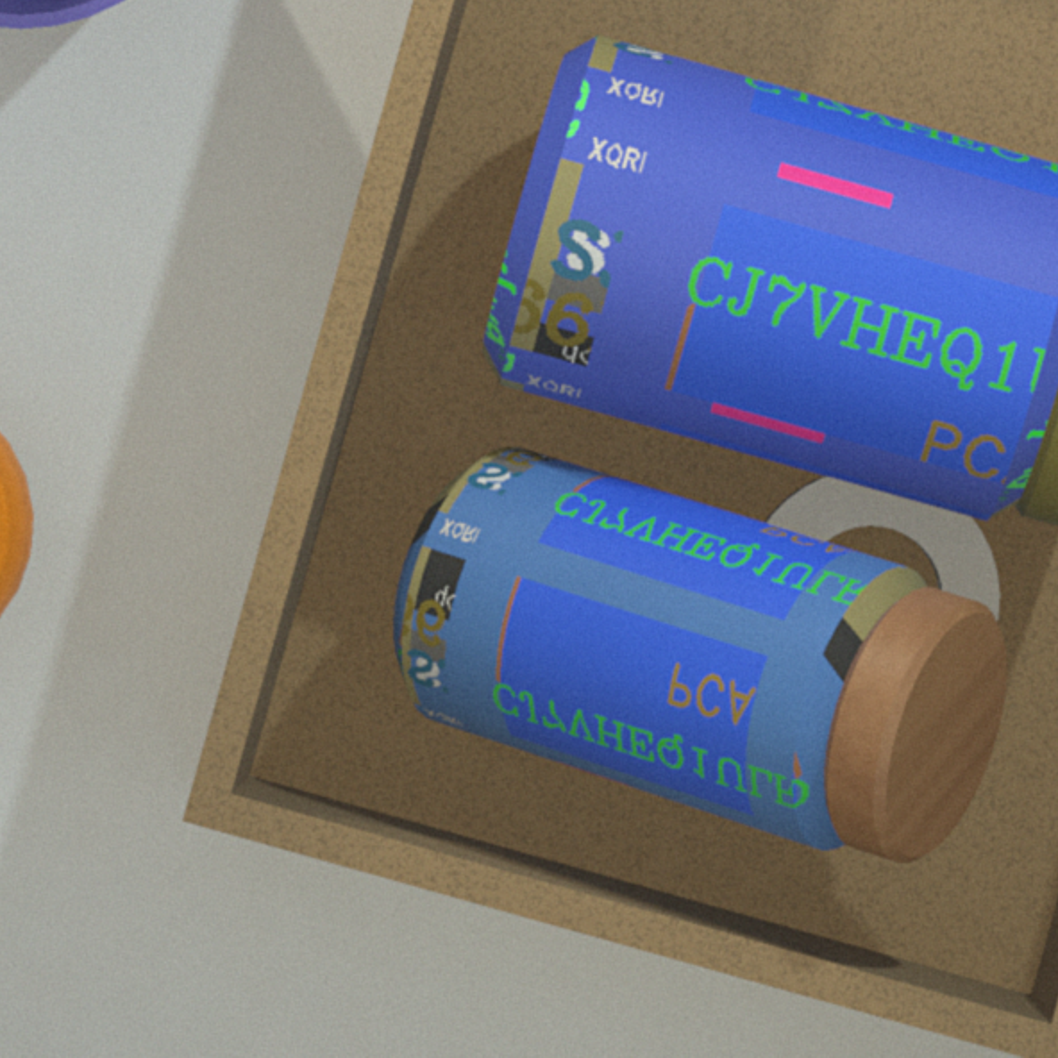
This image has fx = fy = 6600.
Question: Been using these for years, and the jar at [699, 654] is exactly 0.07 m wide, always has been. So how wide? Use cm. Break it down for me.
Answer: Real size ≈ 7.0 cm (as stated)
Answer: 7.0 cm
